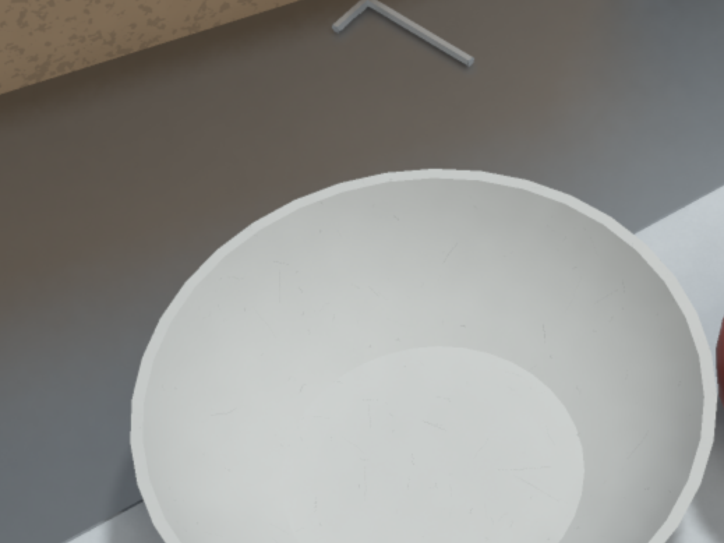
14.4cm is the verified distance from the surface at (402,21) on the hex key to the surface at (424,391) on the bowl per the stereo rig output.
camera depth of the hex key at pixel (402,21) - 80.6cm
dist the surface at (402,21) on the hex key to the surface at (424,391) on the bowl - 14.4cm
